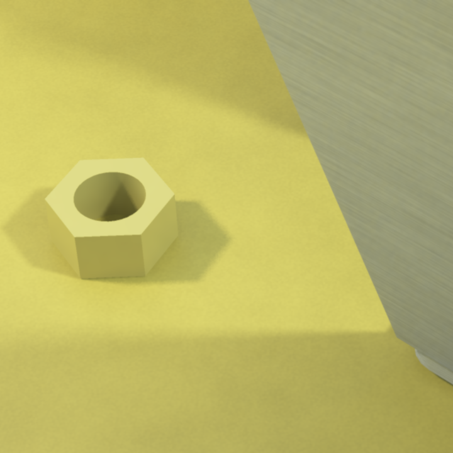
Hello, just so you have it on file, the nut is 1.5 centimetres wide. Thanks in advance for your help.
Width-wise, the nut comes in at 1.5 centimetres.
